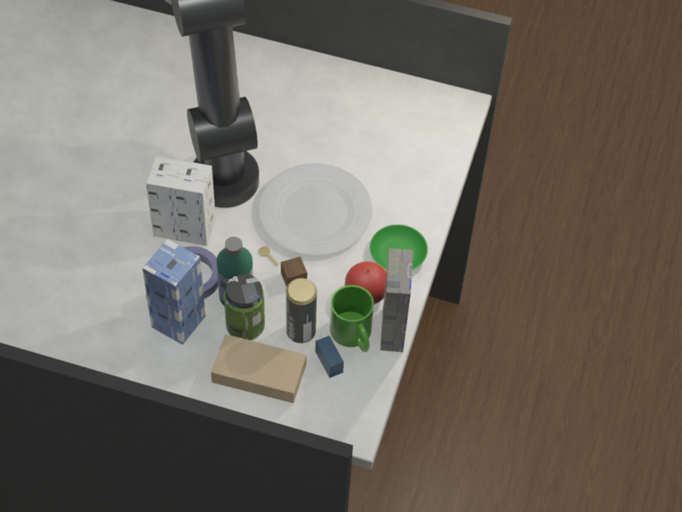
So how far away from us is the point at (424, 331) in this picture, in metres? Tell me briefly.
It's roughly 3.4 m from the lens.
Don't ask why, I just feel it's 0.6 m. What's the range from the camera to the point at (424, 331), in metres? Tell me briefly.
Approximately 3.4 m.
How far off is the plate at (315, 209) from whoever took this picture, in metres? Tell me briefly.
That's 2.6 m.
